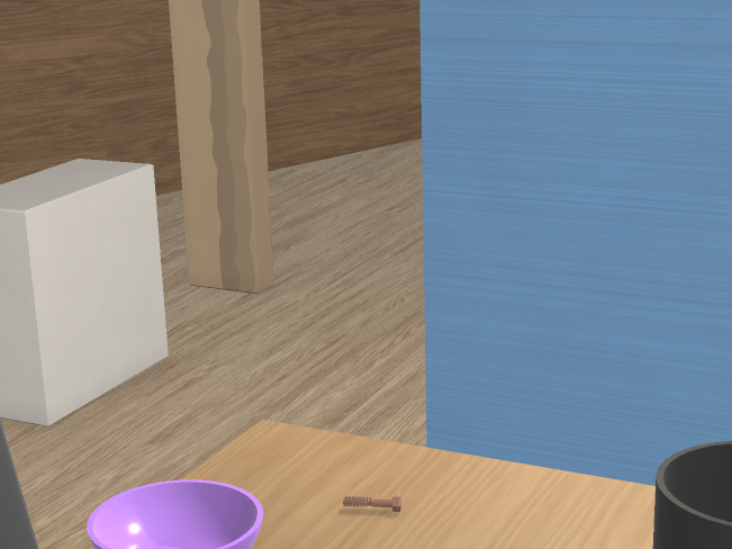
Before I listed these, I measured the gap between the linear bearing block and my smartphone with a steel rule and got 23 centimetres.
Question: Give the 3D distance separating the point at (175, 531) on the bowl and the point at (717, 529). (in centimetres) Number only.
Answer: 31.2

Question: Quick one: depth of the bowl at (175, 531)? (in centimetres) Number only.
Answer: 74.4

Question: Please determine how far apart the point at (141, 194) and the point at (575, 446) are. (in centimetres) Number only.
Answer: 178.2

